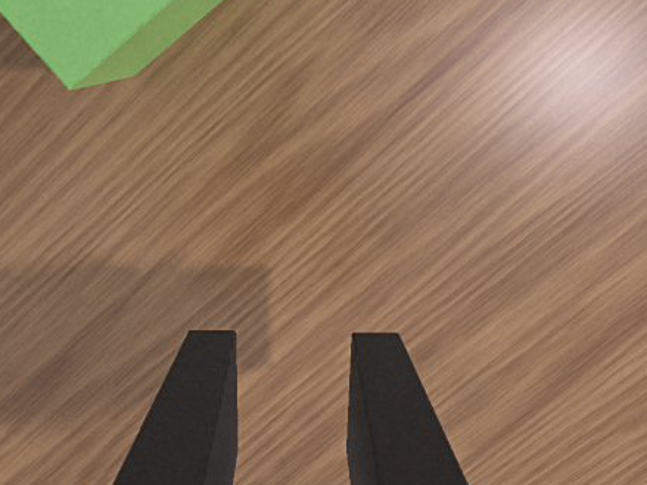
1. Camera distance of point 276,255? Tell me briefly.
Roughly 13.4 centimeters.
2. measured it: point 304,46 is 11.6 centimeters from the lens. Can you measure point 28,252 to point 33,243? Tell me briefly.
I get 0.2 centimeters.
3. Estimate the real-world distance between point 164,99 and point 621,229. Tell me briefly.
Straight line: 9.6 centimeters.
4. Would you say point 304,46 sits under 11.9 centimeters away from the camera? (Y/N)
Y
